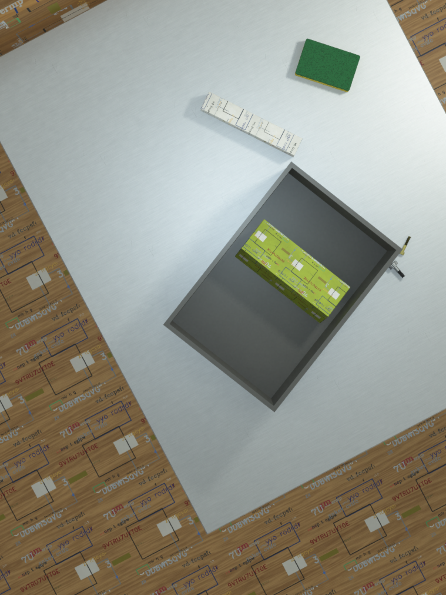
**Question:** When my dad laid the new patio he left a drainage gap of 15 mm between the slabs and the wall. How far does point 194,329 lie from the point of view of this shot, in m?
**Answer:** 3.1m

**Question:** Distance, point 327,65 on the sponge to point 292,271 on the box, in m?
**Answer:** 0.4m

